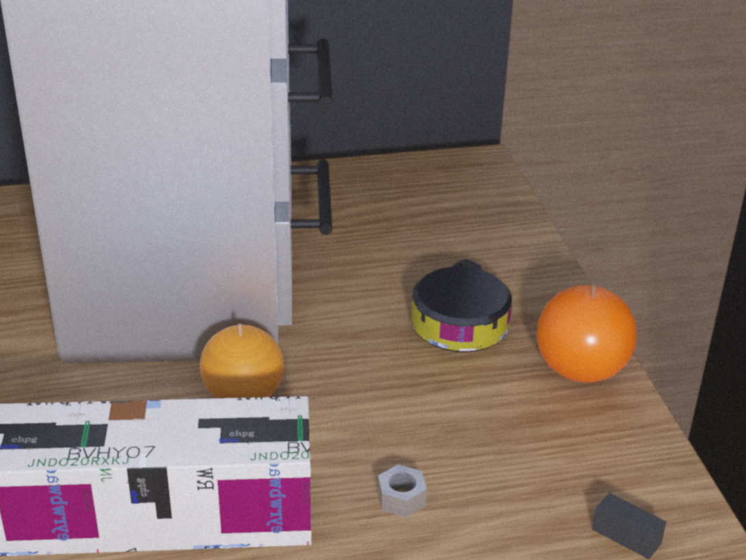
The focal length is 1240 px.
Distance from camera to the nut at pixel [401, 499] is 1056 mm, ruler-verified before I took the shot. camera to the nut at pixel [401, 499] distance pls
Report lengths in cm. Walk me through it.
Distance from the camera = 105.6 cm (from the question)
No estimate is needed, so the answer is 105.6 cm.
